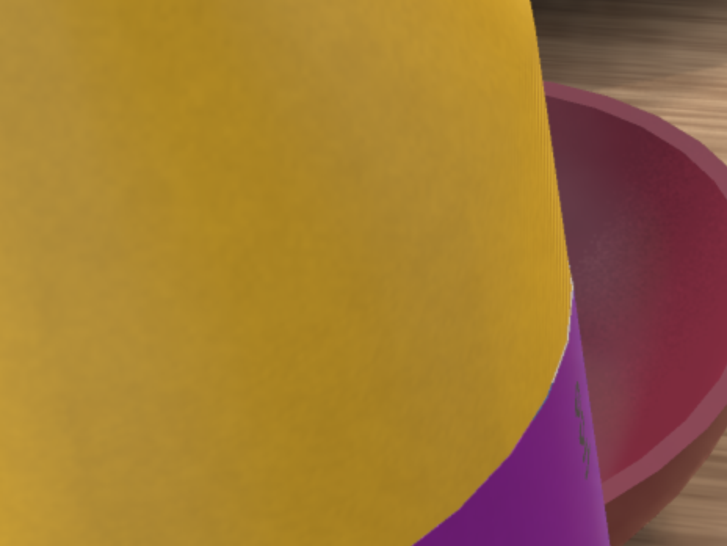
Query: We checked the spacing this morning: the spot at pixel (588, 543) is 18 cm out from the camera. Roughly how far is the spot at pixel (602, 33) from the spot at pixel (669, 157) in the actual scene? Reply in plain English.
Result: It comes to 6.2 cm.
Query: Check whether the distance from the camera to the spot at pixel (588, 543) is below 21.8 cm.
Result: Yep
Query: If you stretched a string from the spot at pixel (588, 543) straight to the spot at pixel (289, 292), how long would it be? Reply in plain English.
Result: It comes to 3.6 cm.
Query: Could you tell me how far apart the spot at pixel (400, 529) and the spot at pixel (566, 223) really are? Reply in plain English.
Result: It comes to 17.3 cm.
